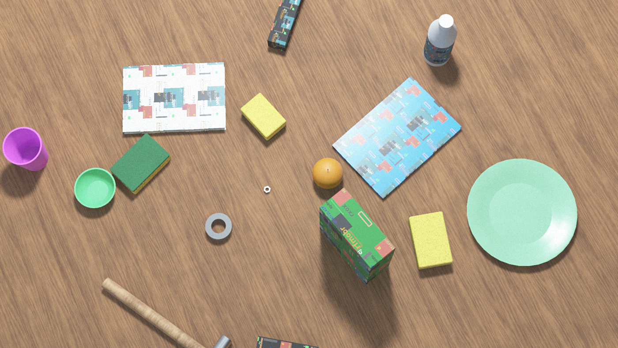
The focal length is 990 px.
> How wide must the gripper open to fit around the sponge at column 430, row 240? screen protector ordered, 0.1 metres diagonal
0.07 metres
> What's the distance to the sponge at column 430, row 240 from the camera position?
2.09 metres
